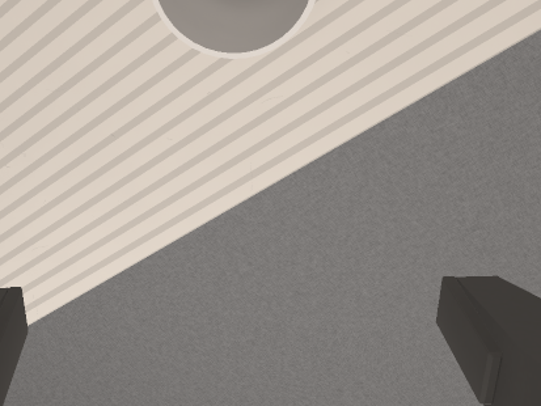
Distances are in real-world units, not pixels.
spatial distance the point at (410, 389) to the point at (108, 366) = 0.83 m
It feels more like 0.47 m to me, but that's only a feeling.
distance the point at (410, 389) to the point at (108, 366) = 0.83 m
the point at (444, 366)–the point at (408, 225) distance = 0.45 m
